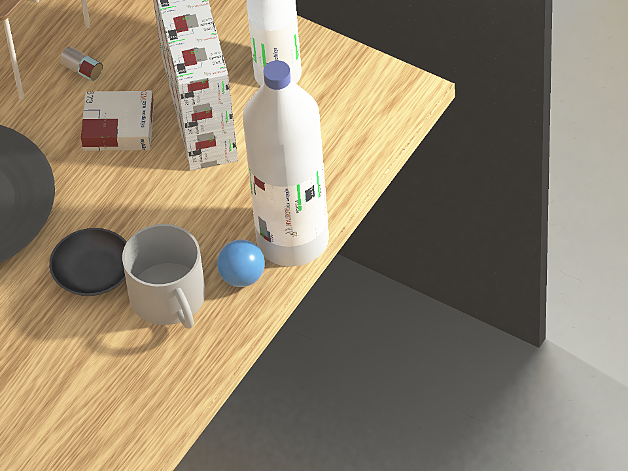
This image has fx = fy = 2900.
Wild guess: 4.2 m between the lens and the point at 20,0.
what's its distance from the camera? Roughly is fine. 3.5 m
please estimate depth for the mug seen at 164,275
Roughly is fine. 3.5 m
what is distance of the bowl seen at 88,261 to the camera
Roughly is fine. 3.5 m
